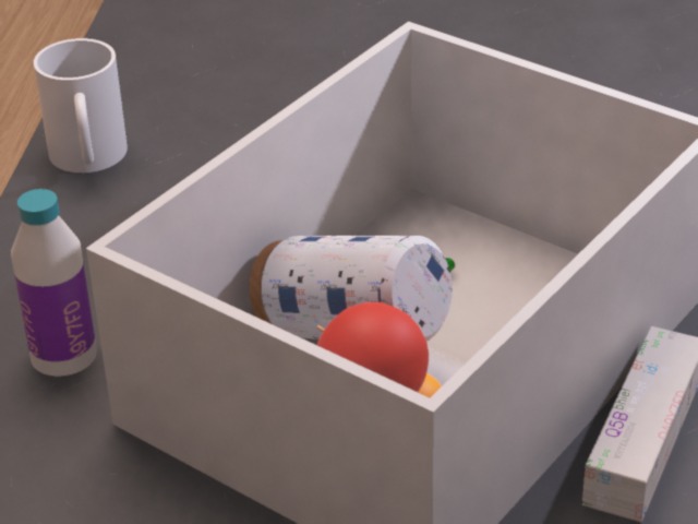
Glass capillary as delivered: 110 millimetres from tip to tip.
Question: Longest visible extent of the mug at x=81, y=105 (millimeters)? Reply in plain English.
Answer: I make the mug at x=81, y=105 about 127 millimetres.

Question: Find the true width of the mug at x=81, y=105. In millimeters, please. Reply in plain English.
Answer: Around 74 millimetres across.

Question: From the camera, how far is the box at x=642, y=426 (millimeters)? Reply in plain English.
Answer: Somewhere near 1194 millimetres.

